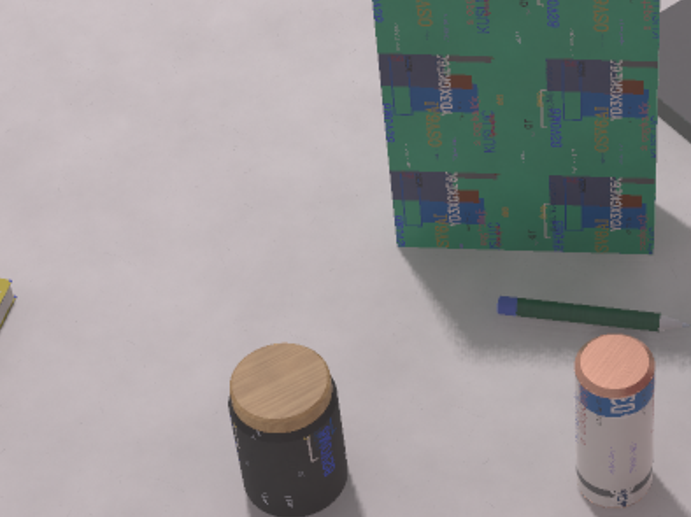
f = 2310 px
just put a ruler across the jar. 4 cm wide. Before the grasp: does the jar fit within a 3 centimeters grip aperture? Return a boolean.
false

